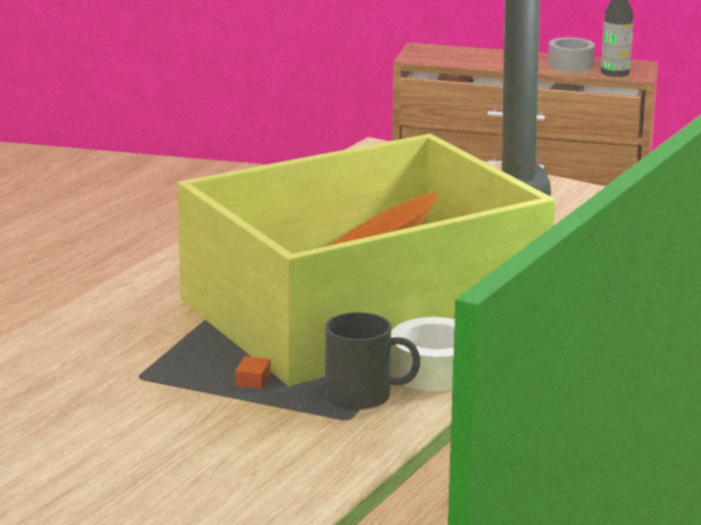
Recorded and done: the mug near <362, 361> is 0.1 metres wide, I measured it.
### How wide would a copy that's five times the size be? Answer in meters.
0.5

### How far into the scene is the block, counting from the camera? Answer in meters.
1.97

